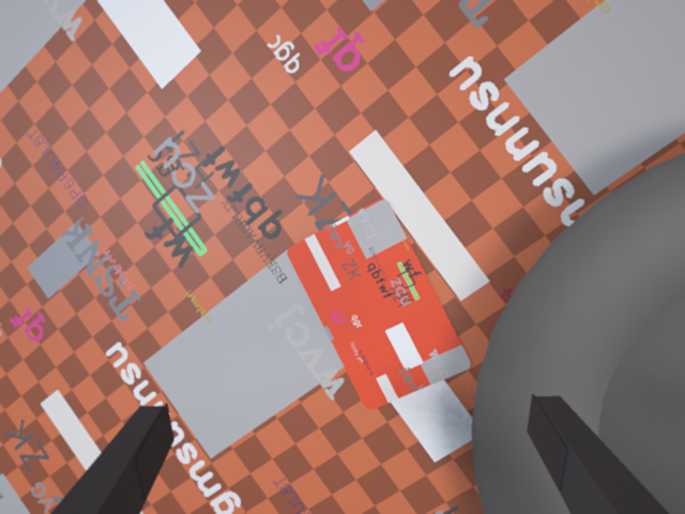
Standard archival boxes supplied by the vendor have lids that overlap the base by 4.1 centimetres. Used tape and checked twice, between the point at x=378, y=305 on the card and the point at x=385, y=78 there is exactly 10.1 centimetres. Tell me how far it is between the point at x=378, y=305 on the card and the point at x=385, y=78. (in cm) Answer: According to the information above, 10.1 centimetres.
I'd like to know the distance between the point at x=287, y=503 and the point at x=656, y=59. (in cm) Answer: It comes to 25.6 centimetres.
